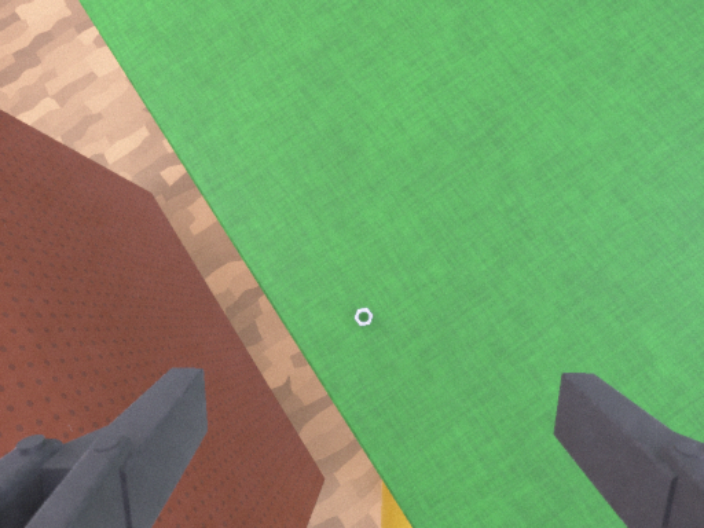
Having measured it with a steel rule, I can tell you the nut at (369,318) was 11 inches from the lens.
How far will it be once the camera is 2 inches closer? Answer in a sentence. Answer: It works out to 9 inches.
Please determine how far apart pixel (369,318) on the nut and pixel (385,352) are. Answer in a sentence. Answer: It comes to 1.1 inches.
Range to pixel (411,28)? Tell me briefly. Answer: 12.4 inches.
